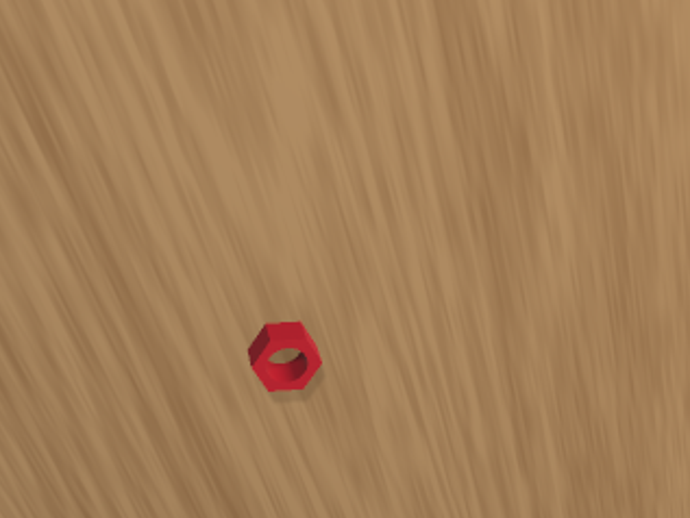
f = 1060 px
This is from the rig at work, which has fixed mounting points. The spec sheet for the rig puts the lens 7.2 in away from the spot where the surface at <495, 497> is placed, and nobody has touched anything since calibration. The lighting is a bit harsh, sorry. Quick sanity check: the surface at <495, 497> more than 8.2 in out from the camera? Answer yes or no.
no
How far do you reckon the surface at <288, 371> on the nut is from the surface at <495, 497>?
Straight line: 1.9 in.
